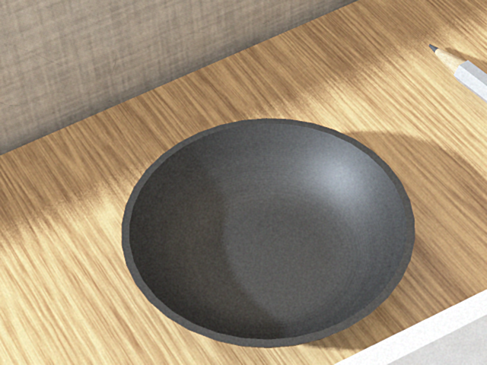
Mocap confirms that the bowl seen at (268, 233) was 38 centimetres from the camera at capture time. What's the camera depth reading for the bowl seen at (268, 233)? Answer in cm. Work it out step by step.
Depth ≈ 38.0 cm (your figure)
Answer: 38.0 cm
